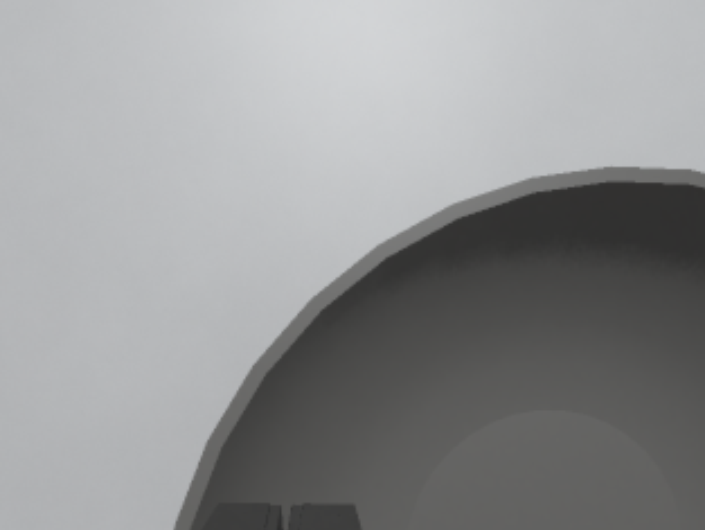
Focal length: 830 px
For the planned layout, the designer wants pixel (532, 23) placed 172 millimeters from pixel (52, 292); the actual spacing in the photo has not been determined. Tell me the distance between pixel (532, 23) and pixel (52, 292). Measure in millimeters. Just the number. 148
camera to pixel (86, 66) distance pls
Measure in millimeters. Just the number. 221
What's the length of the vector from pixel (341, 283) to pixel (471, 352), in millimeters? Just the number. 66
